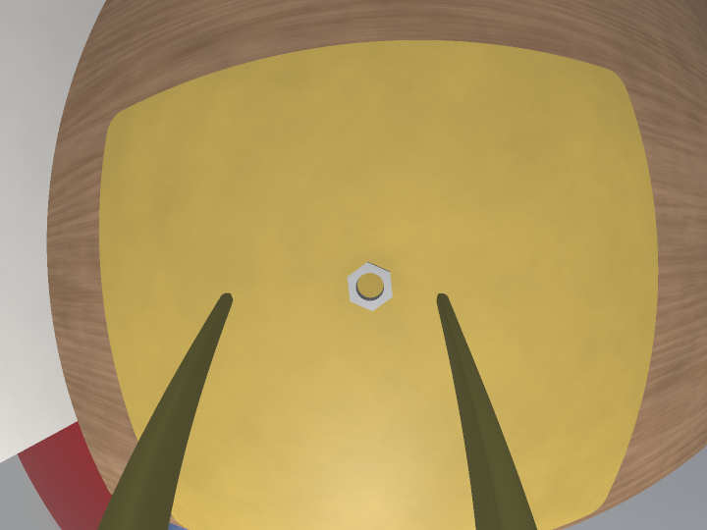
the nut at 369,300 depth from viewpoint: 13.2 cm
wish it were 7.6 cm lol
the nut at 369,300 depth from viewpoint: 13.2 cm
